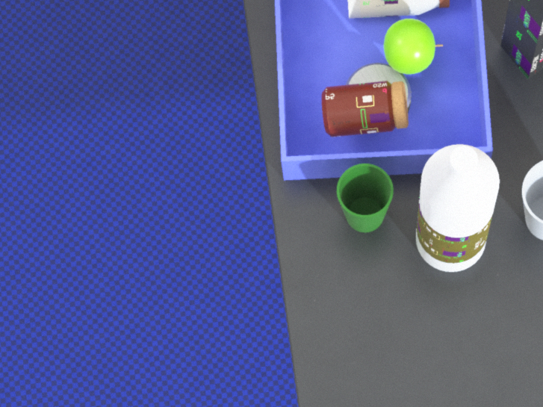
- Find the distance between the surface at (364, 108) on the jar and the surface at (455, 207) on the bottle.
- 0.25 metres
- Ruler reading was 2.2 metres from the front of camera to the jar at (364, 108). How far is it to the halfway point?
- 1.1 metres
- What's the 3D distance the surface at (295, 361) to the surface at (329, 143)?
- 0.29 metres
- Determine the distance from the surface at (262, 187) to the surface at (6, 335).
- 0.47 metres
